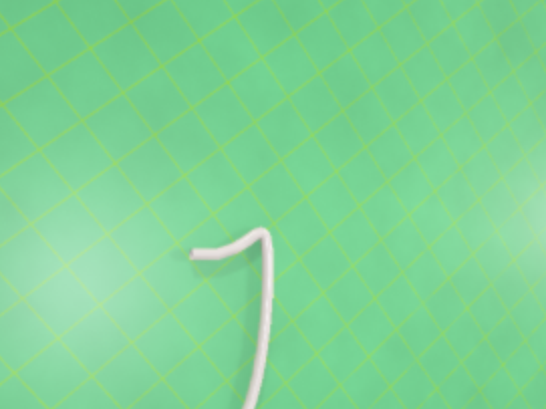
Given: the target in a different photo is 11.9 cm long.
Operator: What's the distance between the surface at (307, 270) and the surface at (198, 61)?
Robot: 14.1 cm
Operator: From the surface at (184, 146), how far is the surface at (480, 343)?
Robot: 25.5 cm
